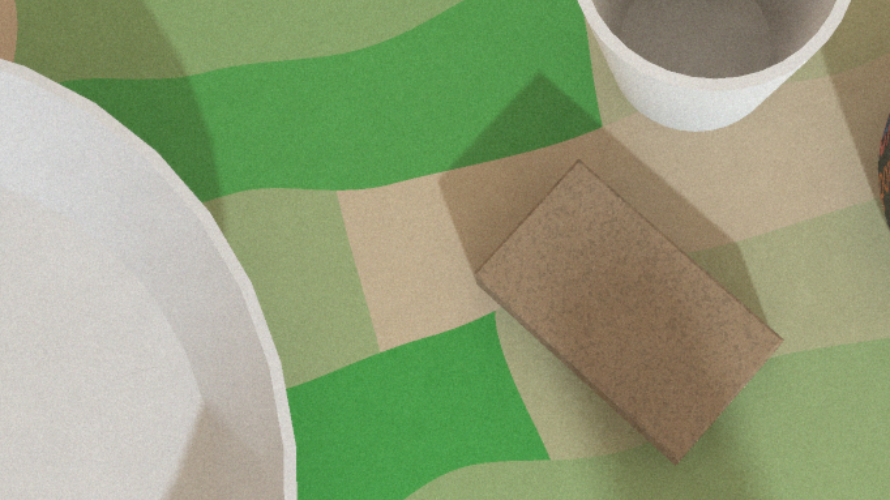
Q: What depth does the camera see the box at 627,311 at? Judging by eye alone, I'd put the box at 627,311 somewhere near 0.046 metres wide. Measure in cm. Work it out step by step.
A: Real size ~ 4.2 cm
Edge pixels: (573, 371), (680, 250)
Apparent size = sqrt((680 - 573)**2 + (371 - 250)**2) = 162 px
Focal length ~ 1930 px
Depth = focal length * real size / apparent size = 1930 * 4.2 / 162 = 50.0 cm
